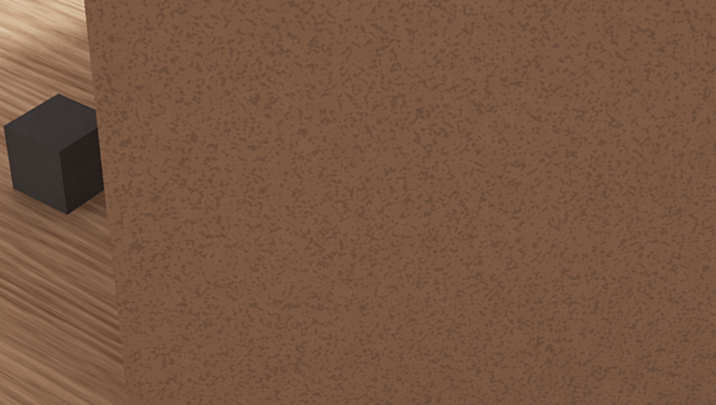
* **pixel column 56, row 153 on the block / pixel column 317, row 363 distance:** 9.7 in.
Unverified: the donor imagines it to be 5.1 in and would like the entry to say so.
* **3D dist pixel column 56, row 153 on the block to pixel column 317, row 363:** 9.7 in.
